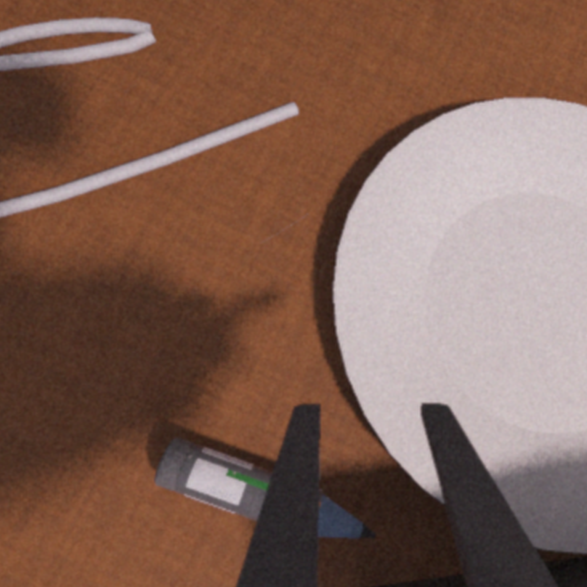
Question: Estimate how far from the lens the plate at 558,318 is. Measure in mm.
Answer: 198 mm.

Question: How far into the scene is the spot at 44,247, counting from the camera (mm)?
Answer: 207 mm.

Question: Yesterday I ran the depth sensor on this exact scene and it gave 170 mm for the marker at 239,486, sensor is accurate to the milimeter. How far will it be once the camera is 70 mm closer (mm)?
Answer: 100 mm.

